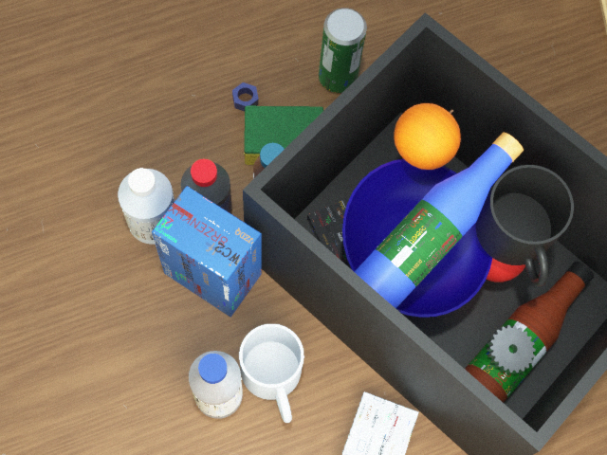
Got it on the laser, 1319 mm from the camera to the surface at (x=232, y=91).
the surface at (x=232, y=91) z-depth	1319 mm
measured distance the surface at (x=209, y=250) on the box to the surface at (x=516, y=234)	359 mm
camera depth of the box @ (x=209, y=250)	1094 mm
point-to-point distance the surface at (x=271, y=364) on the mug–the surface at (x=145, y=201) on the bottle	250 mm
